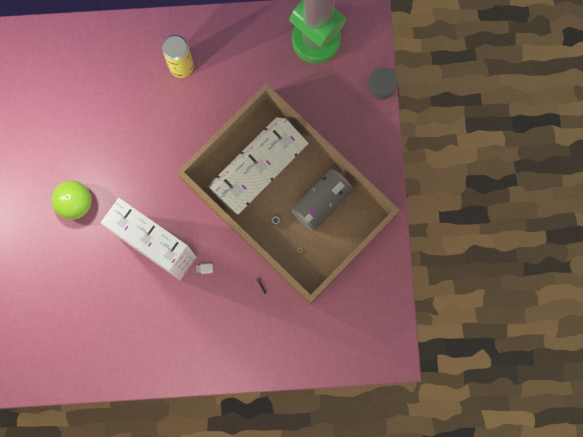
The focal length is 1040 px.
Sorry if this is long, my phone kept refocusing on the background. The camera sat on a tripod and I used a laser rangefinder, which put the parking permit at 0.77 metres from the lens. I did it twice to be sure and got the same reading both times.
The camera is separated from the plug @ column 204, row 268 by 2.16 metres.
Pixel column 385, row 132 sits 2.21 metres from the camera.
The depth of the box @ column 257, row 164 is 2.11 metres.
